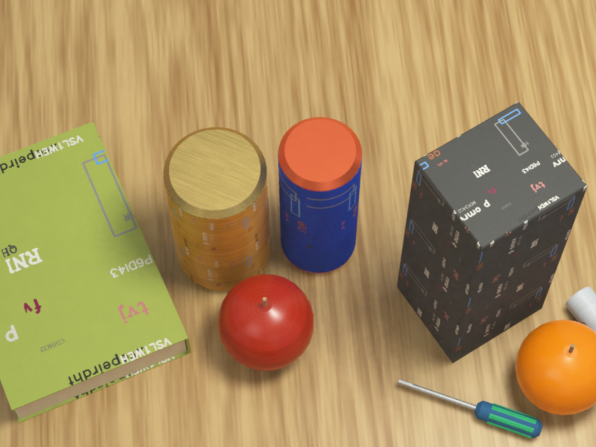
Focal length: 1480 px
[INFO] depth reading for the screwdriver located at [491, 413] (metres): 0.982
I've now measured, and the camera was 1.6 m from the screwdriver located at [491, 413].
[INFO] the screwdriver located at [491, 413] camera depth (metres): 1.6
